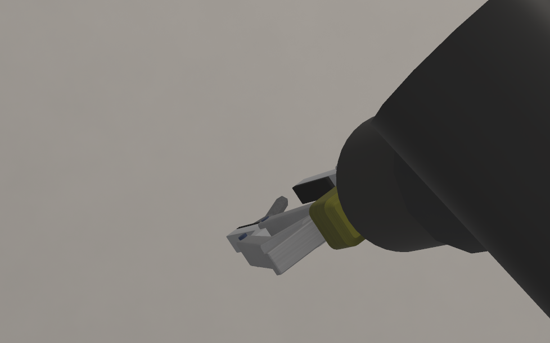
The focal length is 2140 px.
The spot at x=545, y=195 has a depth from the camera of 79.9 cm.
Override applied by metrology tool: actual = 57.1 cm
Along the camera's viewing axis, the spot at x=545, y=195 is 57.1 cm out.
